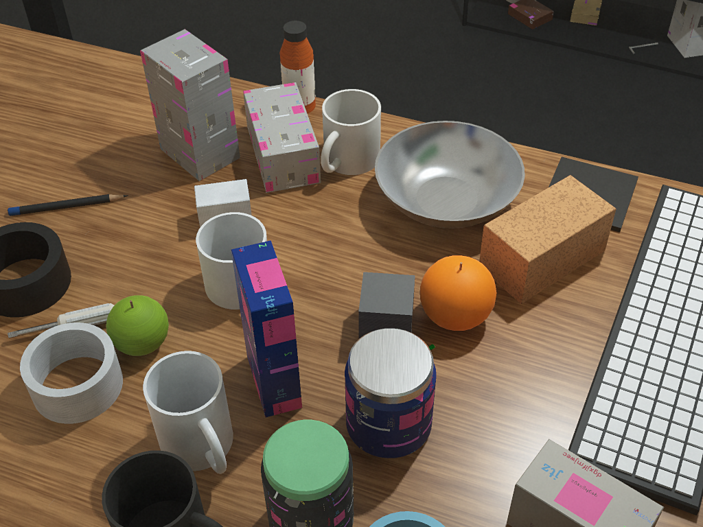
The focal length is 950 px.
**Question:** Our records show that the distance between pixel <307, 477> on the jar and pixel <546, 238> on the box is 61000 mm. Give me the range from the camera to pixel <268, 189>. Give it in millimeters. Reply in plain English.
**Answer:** Depth: 1208 mm.

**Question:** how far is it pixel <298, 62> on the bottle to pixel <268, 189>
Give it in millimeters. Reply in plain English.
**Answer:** 181 mm or so.

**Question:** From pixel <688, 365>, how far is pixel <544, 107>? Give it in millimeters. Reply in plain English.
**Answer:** About 1385 mm.

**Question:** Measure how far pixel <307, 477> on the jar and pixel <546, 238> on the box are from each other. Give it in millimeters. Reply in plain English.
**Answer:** About 411 mm, going by the photo. Is 61000 mm a typo?

